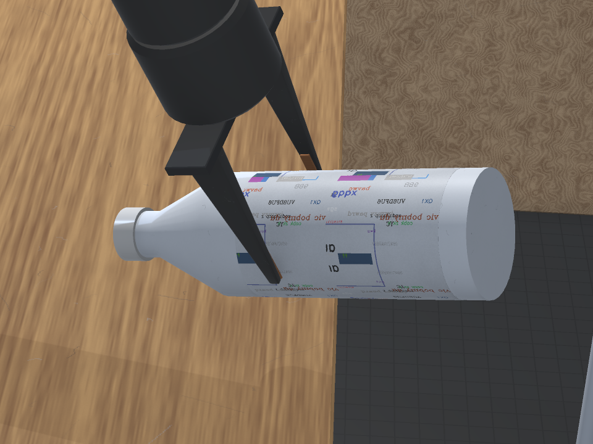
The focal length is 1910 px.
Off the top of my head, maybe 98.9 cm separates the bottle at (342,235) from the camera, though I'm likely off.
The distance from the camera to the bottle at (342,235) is 97.4 cm.
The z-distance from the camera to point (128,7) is 88.6 cm.
